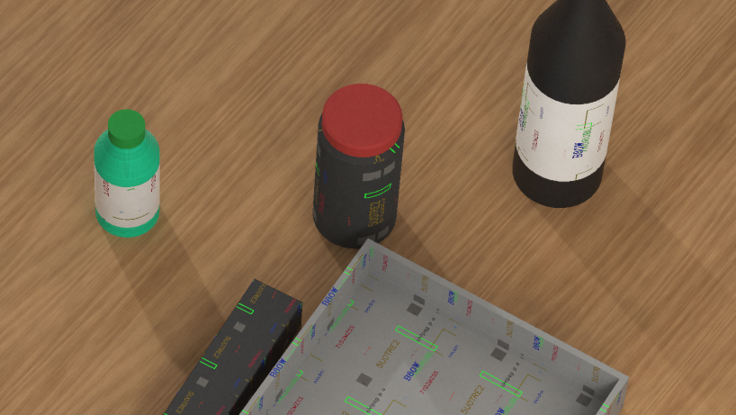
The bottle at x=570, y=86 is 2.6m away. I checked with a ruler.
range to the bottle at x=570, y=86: 2.6m
